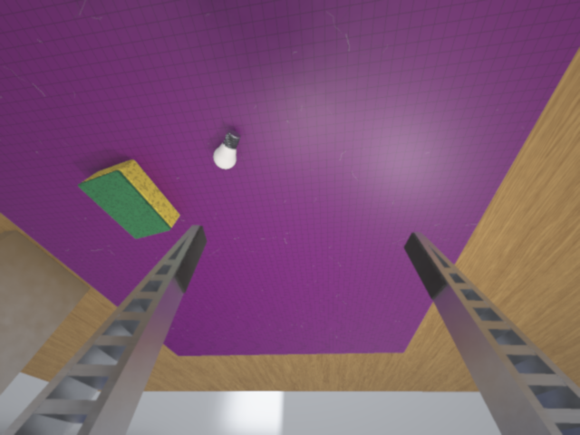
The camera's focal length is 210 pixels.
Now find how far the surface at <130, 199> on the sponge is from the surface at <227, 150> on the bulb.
15.6 cm
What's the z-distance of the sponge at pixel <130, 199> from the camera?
29 cm
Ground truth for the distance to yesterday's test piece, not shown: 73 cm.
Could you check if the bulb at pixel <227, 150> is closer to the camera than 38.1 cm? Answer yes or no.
Yes
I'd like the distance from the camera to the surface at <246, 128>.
26.3 cm
